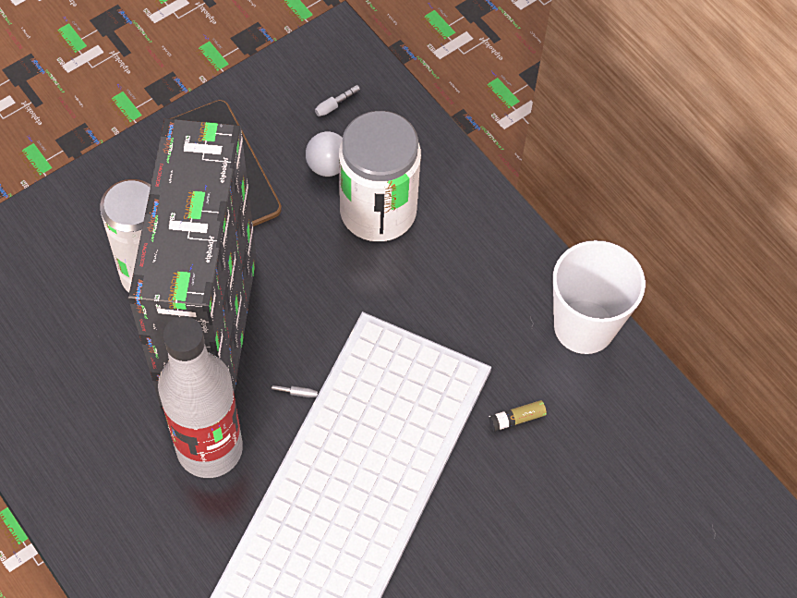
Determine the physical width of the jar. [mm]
72
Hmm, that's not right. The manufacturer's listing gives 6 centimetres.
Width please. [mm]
60
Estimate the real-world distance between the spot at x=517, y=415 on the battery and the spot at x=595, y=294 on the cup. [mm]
120
